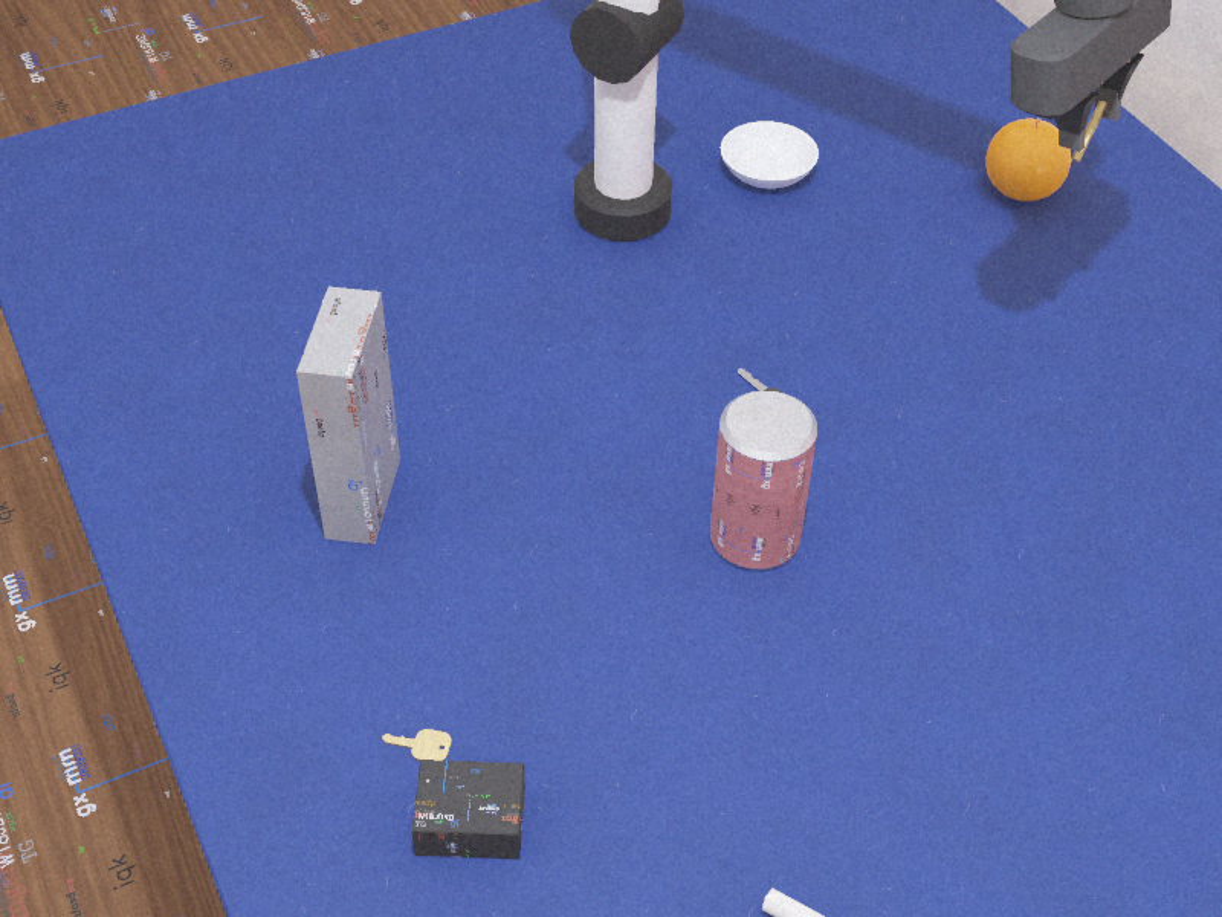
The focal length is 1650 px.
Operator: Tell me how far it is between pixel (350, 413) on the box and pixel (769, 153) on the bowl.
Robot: 58 centimeters.
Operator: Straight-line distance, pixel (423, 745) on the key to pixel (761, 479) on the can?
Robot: 28.4 centimeters.
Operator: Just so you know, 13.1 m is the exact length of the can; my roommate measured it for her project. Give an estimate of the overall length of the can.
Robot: Roughly 13.1 centimeters. The 13.1 m figure must have the wrong number or unit.
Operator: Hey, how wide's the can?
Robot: 6.3 centimeters.
